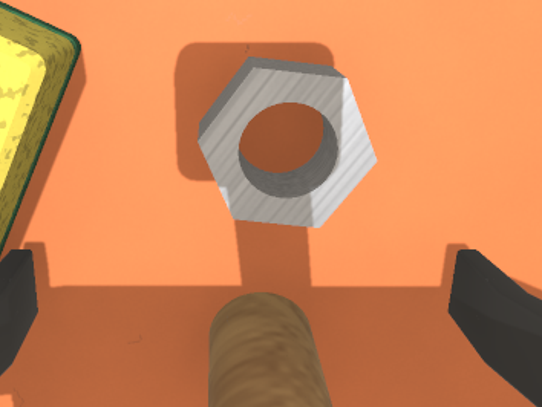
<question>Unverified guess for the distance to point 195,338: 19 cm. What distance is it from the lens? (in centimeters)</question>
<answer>Approximately 15.7 cm.</answer>
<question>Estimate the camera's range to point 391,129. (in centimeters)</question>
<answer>Approximately 14.2 cm.</answer>
